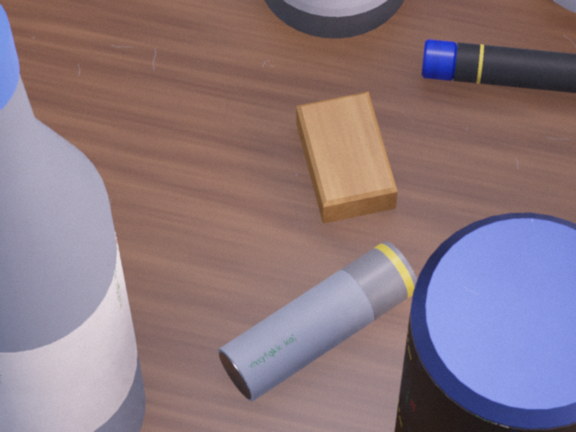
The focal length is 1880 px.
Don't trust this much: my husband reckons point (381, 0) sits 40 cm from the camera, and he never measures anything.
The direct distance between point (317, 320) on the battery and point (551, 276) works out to 12.4 cm.
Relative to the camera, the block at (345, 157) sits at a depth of 66.5 cm.
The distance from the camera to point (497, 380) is 51.2 cm.
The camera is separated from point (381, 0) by 69.3 cm.
